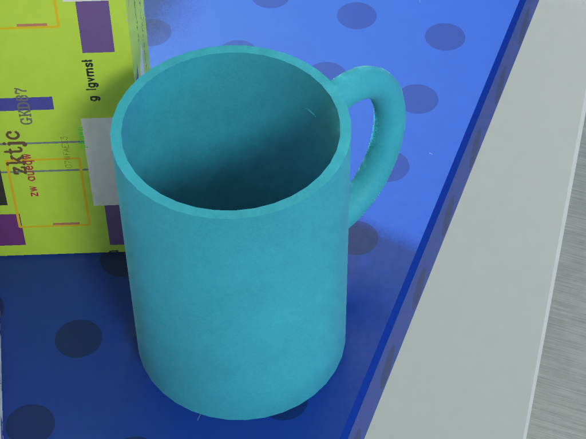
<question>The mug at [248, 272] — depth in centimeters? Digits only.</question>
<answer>44.7</answer>
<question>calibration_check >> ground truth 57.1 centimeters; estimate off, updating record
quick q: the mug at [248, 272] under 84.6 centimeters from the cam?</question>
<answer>Yes</answer>
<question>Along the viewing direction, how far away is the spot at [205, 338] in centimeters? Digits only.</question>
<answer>60.2</answer>
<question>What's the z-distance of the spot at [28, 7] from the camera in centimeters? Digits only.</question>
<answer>58.9</answer>
